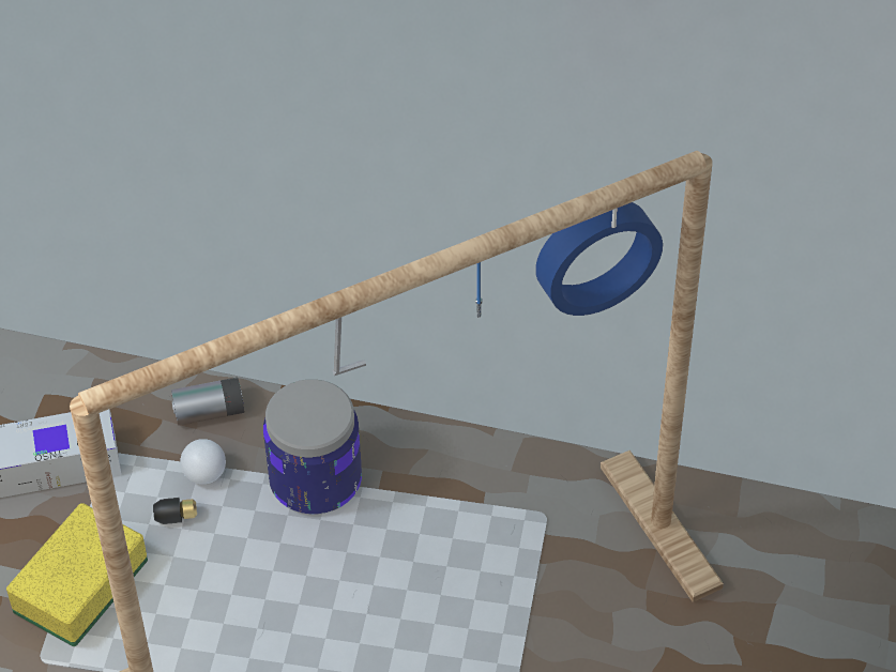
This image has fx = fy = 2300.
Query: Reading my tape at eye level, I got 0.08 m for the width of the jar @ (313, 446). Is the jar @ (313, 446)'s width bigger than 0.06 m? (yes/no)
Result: Yes
